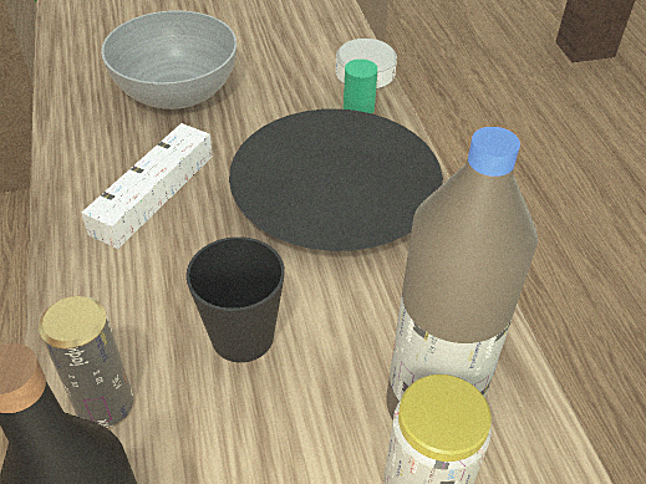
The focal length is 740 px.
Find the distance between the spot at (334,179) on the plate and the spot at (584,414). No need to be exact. About 95 cm.
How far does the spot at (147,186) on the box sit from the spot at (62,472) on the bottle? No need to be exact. About 48 cm.
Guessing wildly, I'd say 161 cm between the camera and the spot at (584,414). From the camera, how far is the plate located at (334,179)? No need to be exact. About 90 cm.
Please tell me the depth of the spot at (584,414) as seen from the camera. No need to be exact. About 155 cm.
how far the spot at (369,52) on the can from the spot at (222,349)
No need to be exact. About 52 cm.
